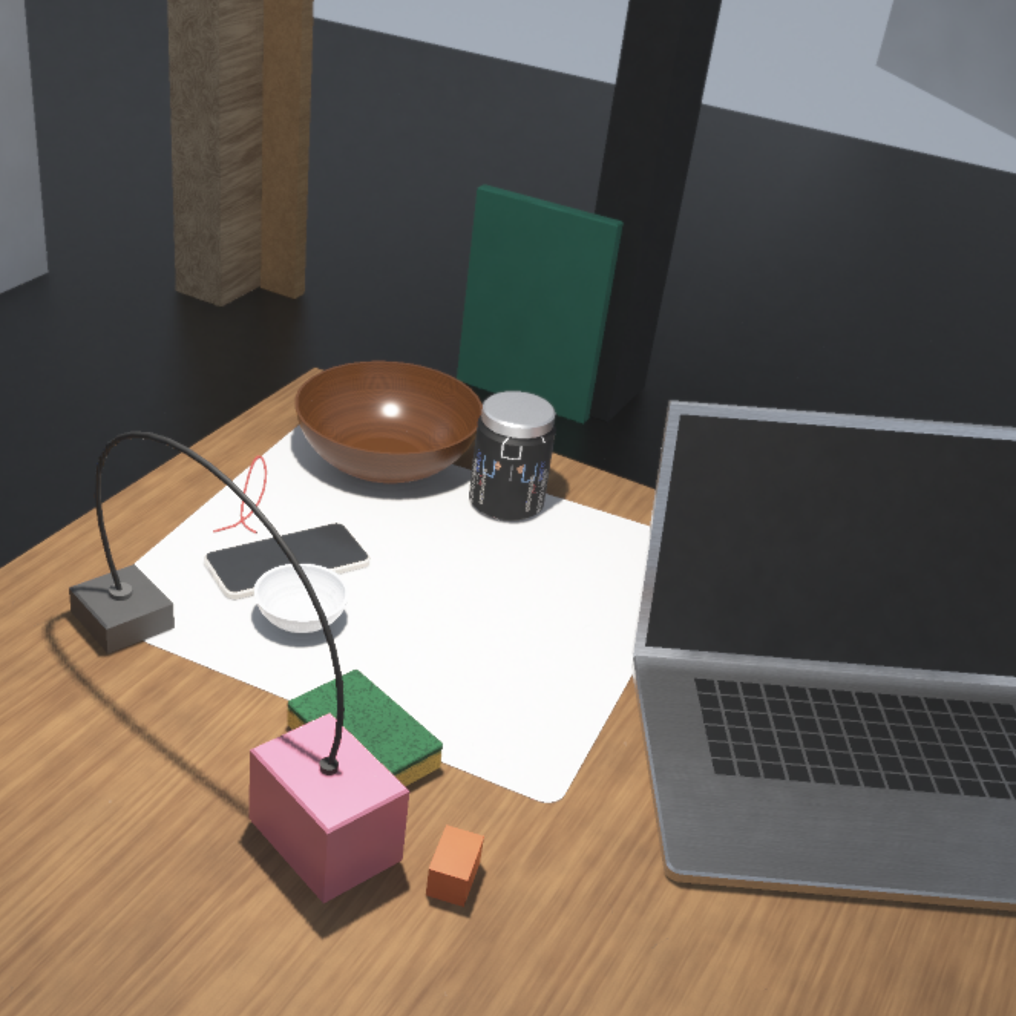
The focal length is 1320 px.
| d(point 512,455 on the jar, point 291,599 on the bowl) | 25.8 centimeters |
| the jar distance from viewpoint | 125.6 centimeters |
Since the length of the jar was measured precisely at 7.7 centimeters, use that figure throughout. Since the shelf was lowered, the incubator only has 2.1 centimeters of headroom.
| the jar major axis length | 7.7 centimeters |
